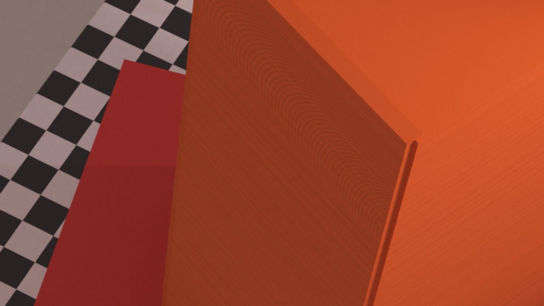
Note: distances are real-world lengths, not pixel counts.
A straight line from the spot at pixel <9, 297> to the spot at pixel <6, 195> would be 0.11 meters long.
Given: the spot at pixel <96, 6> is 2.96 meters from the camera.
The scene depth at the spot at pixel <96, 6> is 2.96 meters.
